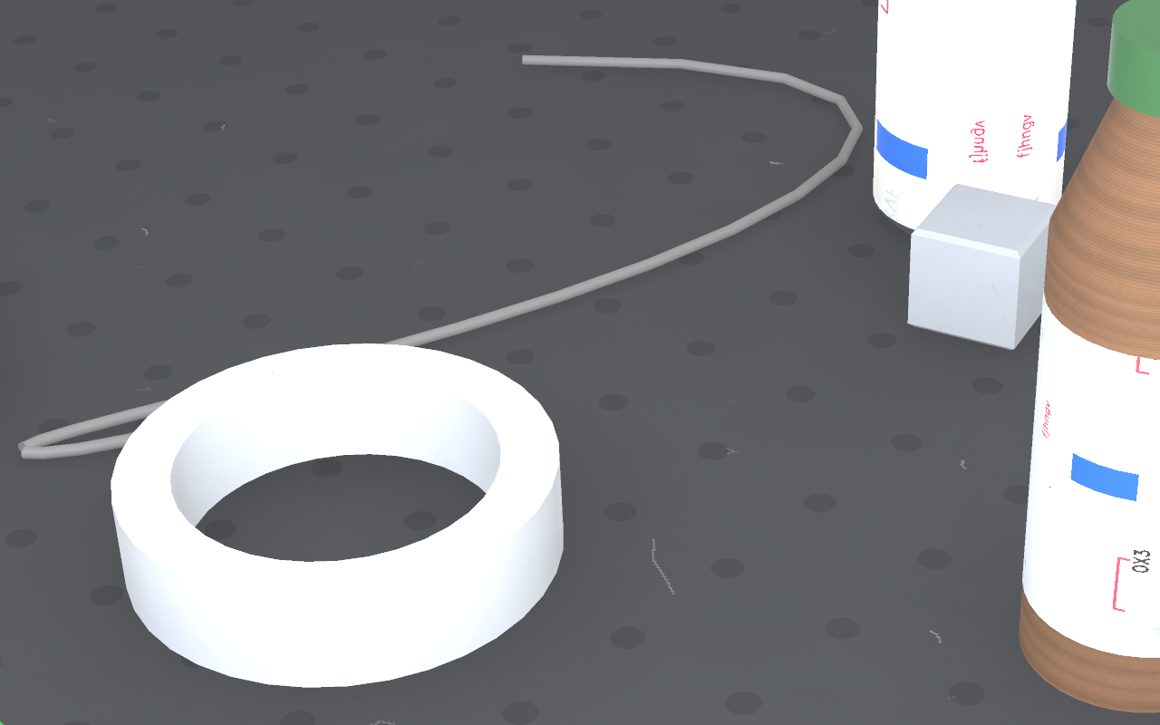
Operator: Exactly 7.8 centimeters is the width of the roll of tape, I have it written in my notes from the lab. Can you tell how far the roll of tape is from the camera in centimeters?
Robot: 40.8 centimeters
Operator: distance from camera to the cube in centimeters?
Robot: 49.2 centimeters
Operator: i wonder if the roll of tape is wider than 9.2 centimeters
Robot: no
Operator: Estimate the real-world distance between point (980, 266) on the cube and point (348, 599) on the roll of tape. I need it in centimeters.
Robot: 15.7 centimeters
